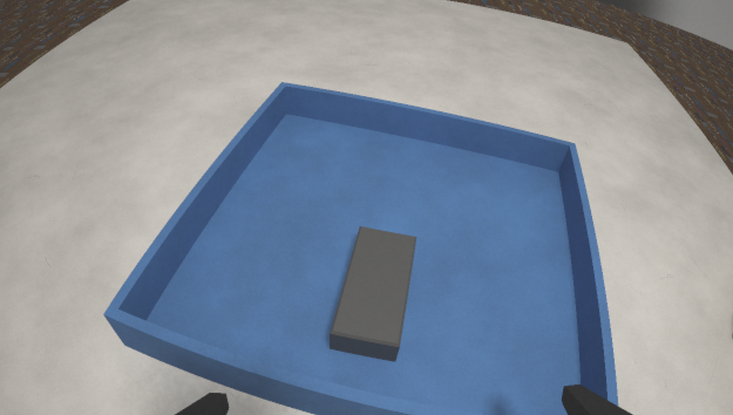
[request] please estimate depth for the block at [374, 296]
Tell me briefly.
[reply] About 8 in from the camera.
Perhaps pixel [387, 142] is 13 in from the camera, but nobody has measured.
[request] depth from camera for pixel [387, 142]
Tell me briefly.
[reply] Roughly 12 in from the viewpoint.
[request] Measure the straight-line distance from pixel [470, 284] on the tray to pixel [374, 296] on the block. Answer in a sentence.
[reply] My estimate is 2 in.
